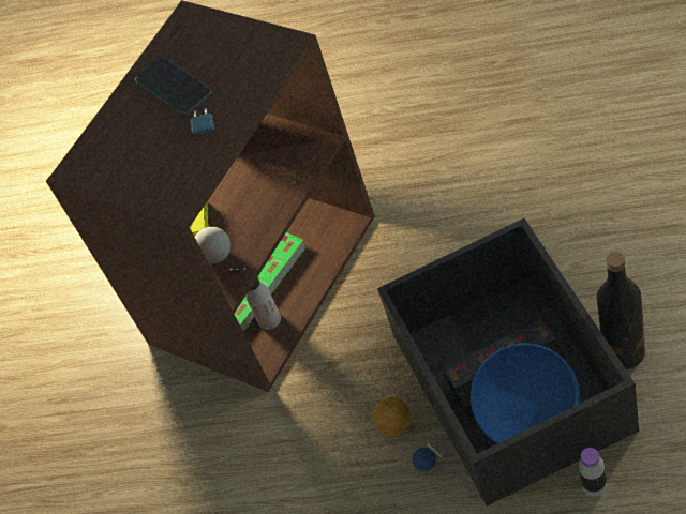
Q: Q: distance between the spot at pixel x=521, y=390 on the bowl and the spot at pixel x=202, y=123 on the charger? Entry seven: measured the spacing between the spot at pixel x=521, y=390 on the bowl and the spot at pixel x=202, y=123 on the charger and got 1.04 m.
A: 1.04 m
